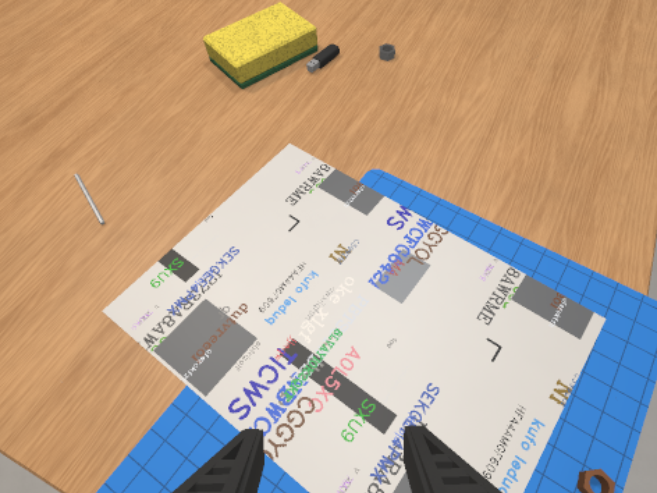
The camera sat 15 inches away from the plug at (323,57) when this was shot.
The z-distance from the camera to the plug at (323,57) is 15 inches.
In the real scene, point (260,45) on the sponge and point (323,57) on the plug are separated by 2 inches, point to point.
